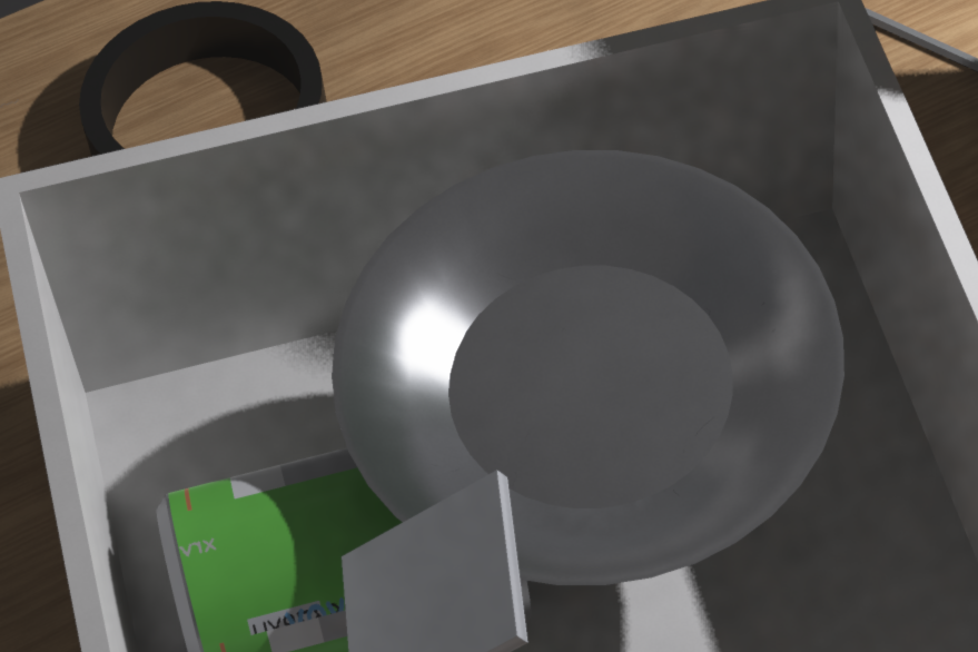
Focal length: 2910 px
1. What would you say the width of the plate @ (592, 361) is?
6.5 inches.
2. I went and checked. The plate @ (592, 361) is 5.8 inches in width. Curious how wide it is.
5.8 inches.
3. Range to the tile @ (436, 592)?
31.1 inches.
